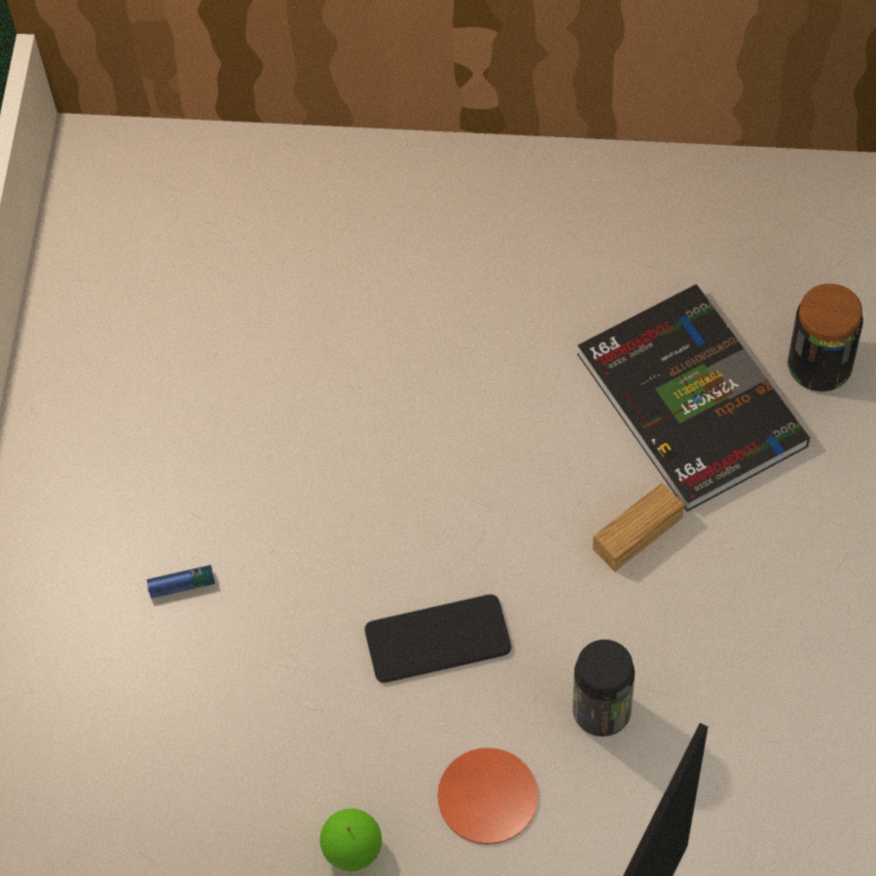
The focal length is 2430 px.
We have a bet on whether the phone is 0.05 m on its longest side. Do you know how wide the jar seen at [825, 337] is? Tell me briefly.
0.07 m, roughly.

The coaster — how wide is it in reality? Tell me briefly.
0.1 m wide.

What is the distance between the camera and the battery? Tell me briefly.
Roughly 2.56 m.

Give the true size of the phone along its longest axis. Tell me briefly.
Around 0.14 m, longest side.

